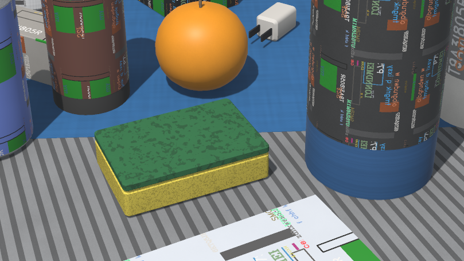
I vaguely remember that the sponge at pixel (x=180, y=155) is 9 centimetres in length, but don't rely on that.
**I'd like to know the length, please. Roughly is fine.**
Along its longest axis, the sponge at pixel (x=180, y=155) measures 11 centimetres.

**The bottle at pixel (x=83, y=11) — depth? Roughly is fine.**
The bottle at pixel (x=83, y=11) sits 61 centimetres from the camera.

